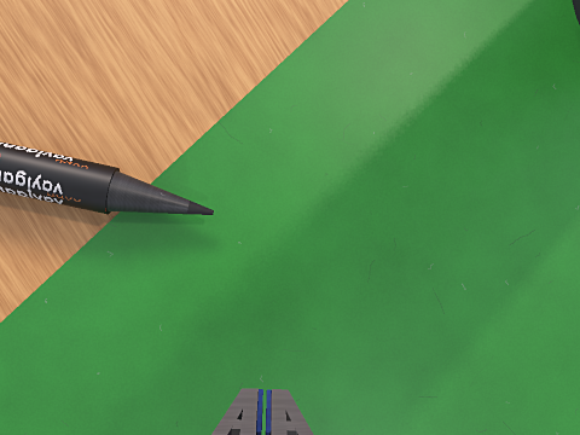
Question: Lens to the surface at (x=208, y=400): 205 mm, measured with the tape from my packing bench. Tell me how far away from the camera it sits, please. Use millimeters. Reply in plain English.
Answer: From what you told me, 205 mm.

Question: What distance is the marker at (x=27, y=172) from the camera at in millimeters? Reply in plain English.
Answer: 181 mm from the camera.

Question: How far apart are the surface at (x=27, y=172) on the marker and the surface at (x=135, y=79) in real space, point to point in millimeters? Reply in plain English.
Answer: I get 56 mm.

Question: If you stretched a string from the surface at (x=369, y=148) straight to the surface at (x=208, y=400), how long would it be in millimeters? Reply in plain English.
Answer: I get 122 mm.

